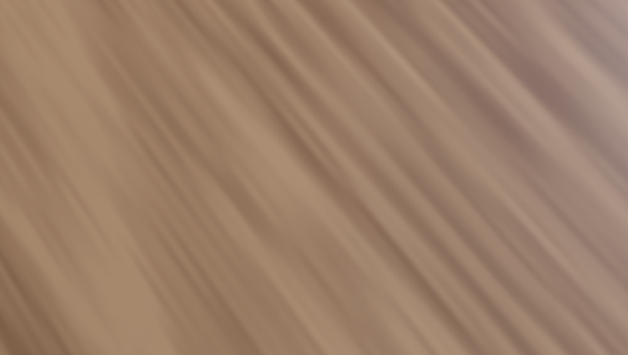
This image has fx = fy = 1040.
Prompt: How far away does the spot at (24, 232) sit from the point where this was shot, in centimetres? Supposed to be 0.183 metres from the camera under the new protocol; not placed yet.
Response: 15.7

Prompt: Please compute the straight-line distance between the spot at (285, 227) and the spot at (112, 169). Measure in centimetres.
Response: 3

